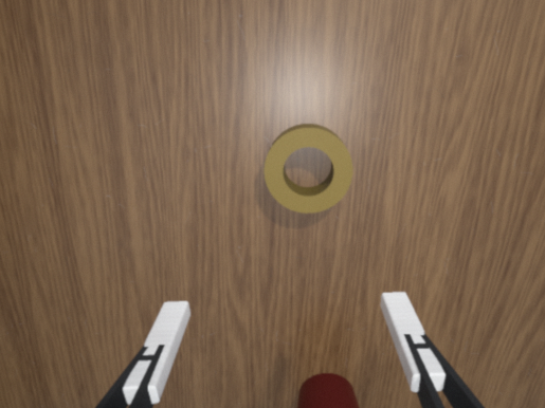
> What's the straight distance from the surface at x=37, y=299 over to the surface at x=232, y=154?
0.199 m
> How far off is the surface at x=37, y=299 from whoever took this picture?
0.289 m
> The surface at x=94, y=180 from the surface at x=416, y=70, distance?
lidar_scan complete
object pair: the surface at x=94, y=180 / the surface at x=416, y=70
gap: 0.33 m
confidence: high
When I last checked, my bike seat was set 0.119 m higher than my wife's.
0.33 m
